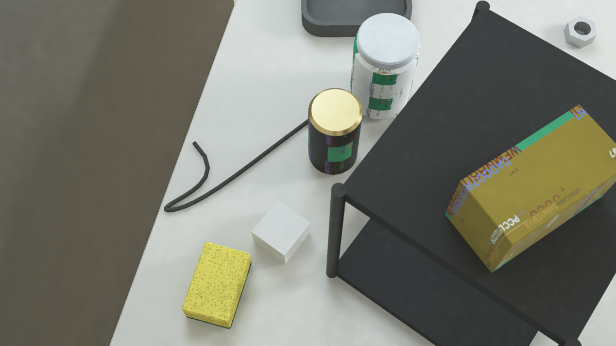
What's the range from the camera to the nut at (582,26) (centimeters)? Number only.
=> 106.3
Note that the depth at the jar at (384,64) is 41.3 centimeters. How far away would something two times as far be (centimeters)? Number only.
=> 82.6
